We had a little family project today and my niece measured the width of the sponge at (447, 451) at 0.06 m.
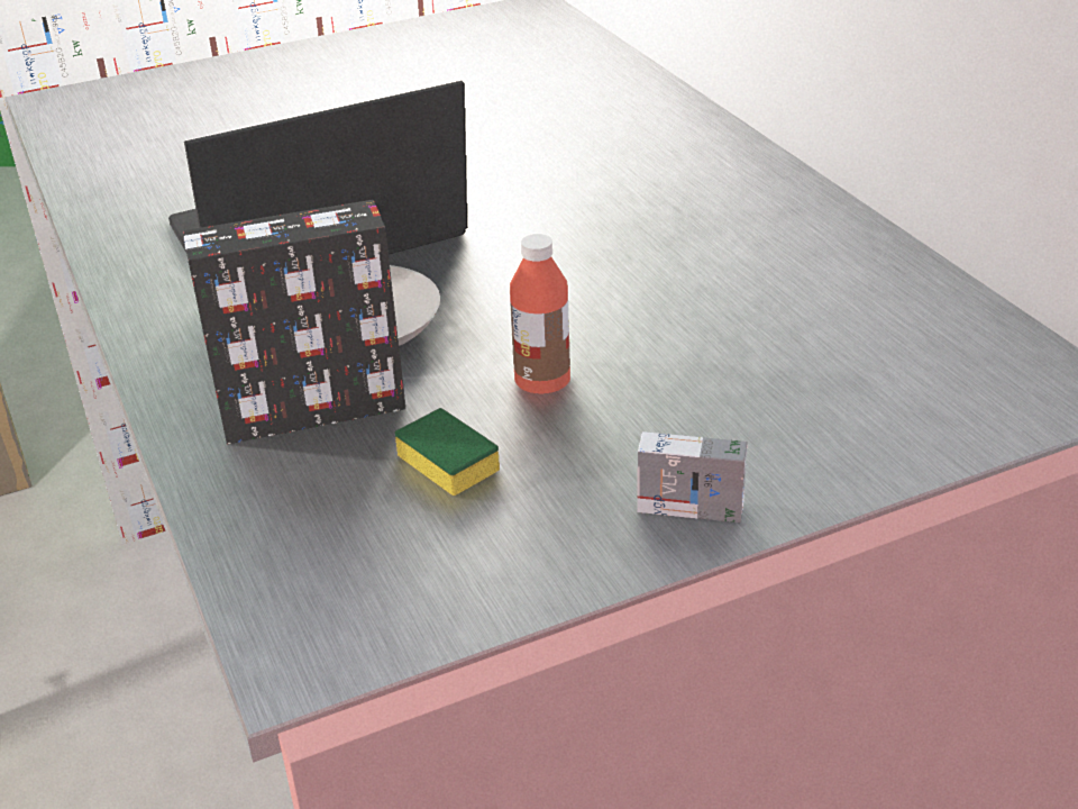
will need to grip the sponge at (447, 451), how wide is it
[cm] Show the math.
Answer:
Actual size = 6.0 cm (your figure)
So the width is 6.0 cm.
